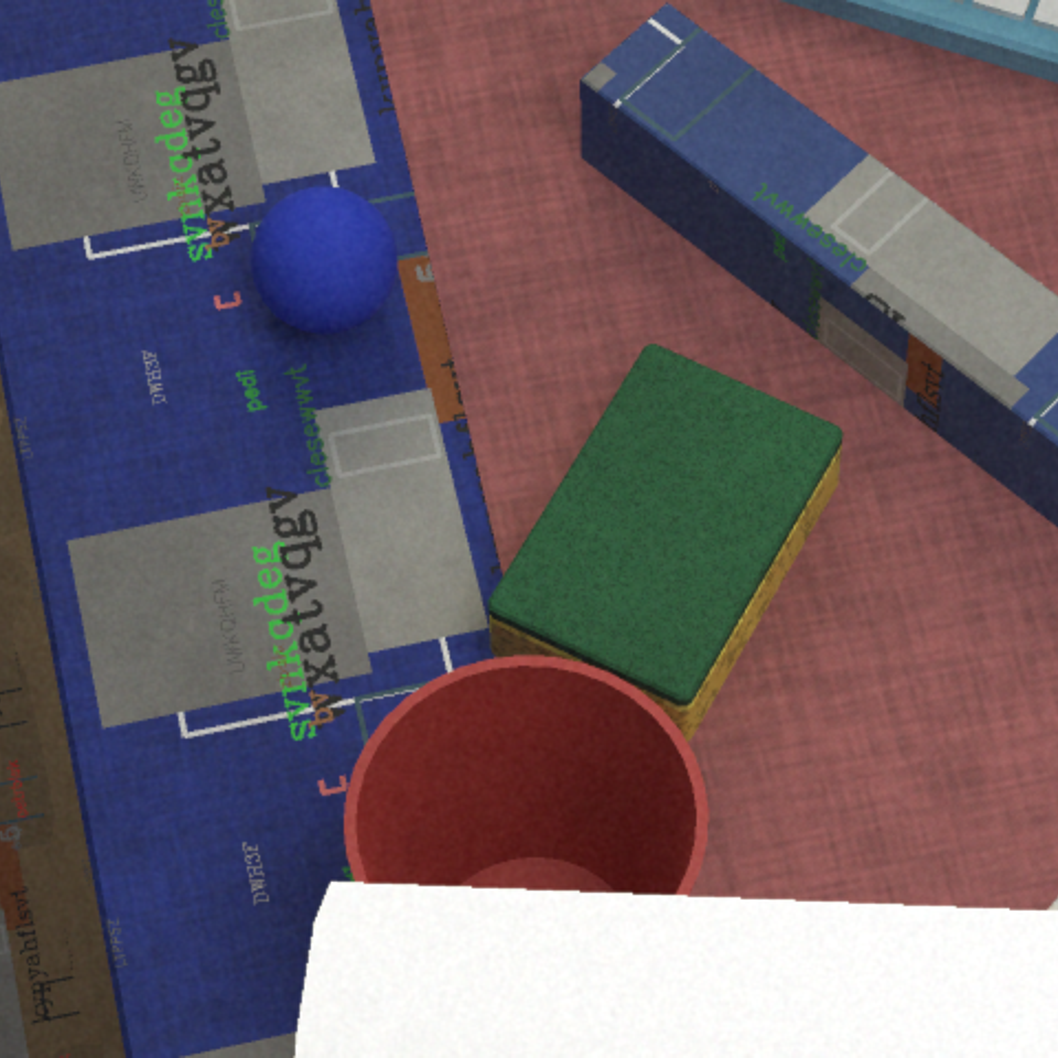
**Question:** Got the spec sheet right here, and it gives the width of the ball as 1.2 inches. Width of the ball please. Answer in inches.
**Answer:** 1.2 inches

